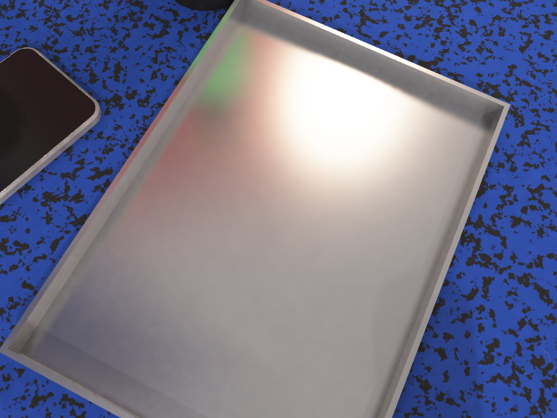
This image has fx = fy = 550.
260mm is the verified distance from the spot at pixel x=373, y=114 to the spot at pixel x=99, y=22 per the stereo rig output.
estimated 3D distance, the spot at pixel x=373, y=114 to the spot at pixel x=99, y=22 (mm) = 260
